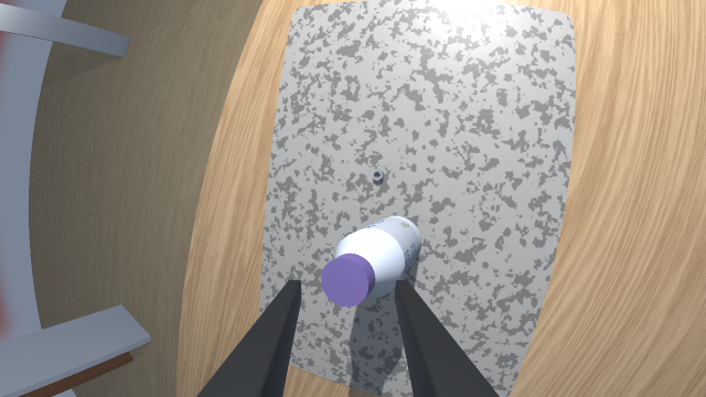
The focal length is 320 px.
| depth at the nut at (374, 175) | 11.9 inches |
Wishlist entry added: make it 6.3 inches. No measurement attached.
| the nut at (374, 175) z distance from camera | 11.9 inches |
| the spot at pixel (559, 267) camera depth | 9.7 inches |
